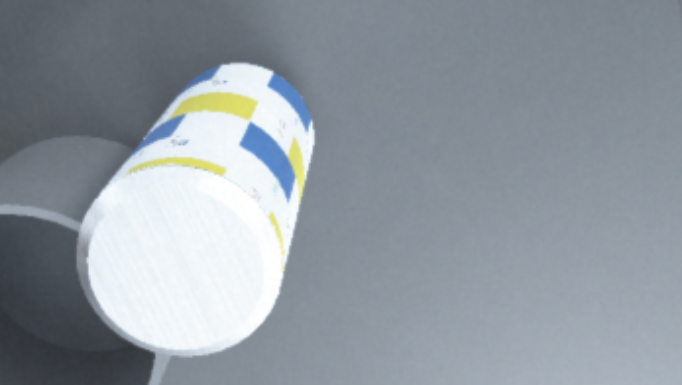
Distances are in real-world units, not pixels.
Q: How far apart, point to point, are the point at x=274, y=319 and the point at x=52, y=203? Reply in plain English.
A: About 4.7 in apart.
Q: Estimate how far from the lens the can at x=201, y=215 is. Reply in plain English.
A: 10.6 in from the camera.
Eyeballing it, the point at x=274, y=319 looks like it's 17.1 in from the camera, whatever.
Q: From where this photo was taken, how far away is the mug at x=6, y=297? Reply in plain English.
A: Maybe 16.6 in.
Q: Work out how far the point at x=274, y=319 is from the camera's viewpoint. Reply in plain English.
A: Approximately 16.7 in.
